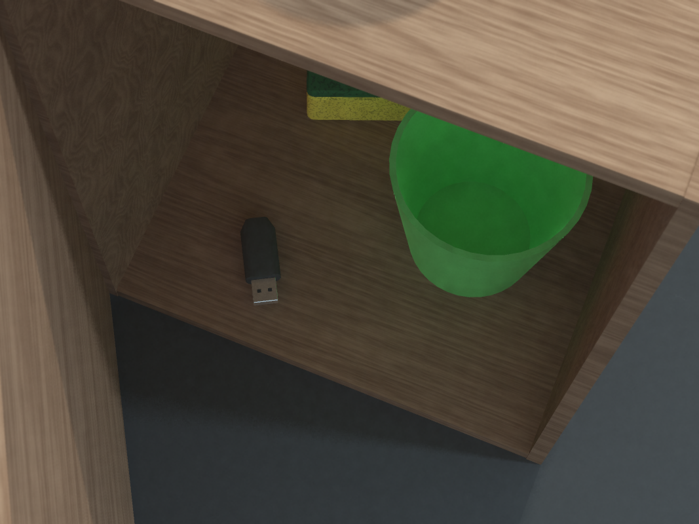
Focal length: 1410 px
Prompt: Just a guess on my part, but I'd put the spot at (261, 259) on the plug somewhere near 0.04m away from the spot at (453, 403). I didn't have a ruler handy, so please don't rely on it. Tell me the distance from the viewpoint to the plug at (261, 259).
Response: 0.69m

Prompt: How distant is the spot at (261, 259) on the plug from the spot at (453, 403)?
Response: 0.12m

